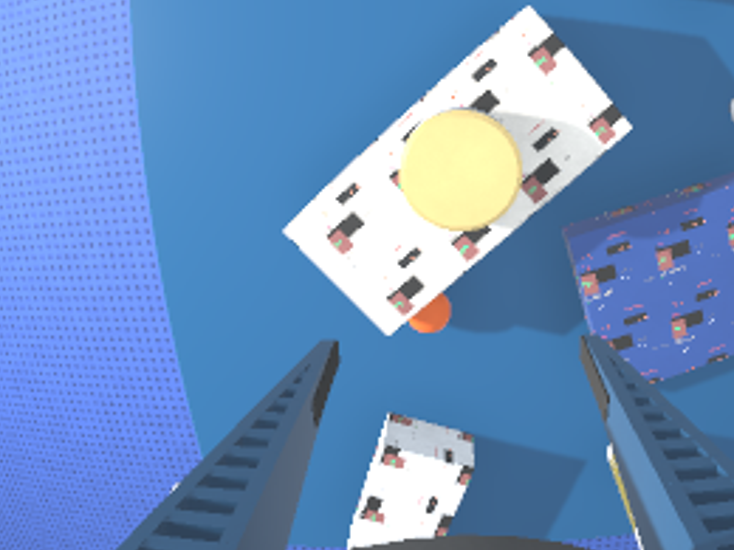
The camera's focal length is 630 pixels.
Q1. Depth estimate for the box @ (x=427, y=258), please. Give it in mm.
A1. 479

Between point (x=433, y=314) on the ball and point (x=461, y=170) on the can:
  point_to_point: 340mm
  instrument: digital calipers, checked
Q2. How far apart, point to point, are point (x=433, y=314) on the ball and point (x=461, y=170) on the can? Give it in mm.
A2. 340

